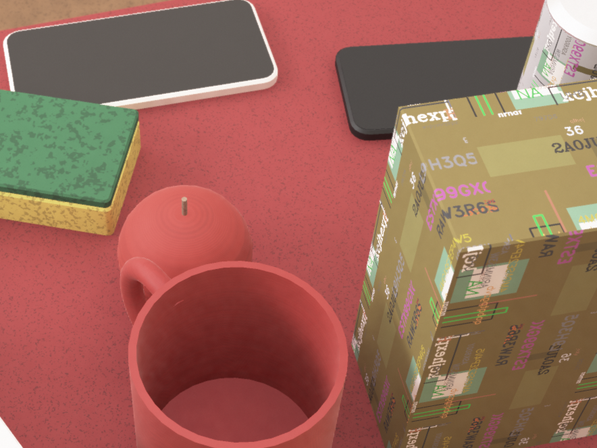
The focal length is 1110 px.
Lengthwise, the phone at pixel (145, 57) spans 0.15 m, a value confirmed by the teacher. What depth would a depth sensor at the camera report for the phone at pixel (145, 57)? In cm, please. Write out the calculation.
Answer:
Physical span ≈ 15.0 cm, as given
Opposite edges: (9, 80), (267, 42)
Apparent span = sqrt((267 - 9)^2 + (80 - 42)^2) = 261 px
Distance from the camera = focal length * physical span / apparent span = 1110 * 15.0 / 261 = 63.8 cm
